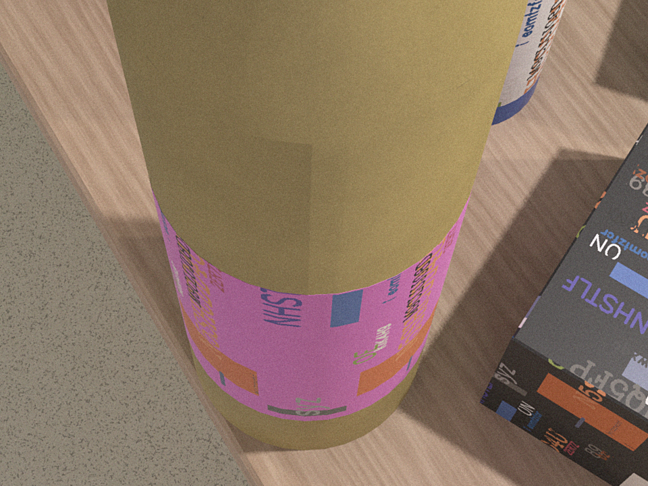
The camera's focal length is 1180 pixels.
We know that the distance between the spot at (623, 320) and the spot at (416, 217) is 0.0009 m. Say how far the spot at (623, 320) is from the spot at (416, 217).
I think there's been a mix-up: it looks like 0.14 m, not 0.0009 m.
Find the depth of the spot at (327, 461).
0.44 m
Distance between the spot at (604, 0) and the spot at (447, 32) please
0.33 m
